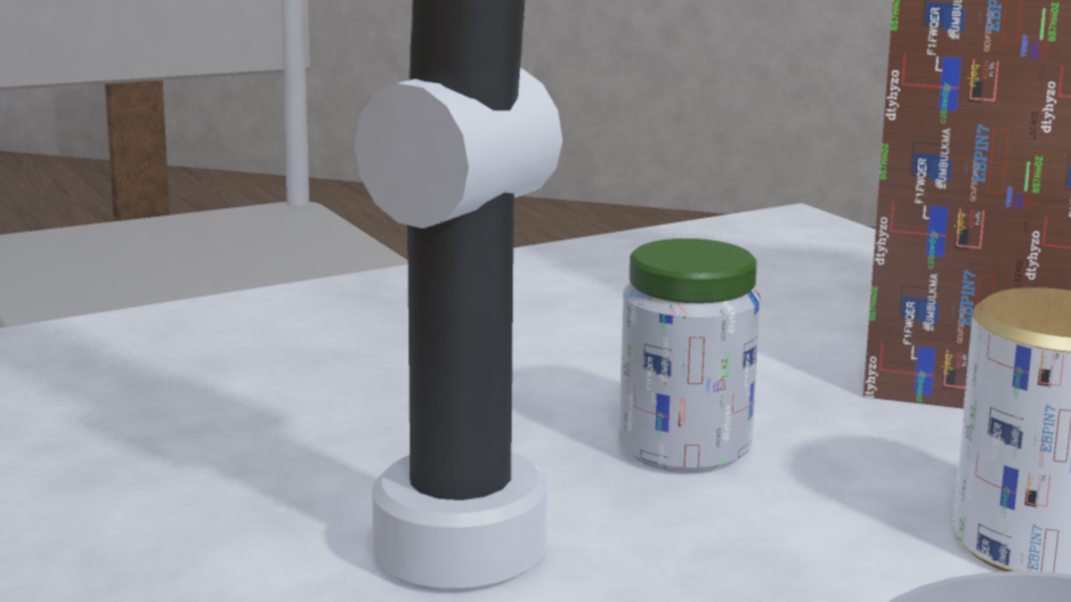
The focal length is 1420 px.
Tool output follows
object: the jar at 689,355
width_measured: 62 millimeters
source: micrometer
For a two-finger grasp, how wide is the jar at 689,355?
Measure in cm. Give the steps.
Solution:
Real size ≈ 6.2 cm (from the question)
Answer: 6.2 cm
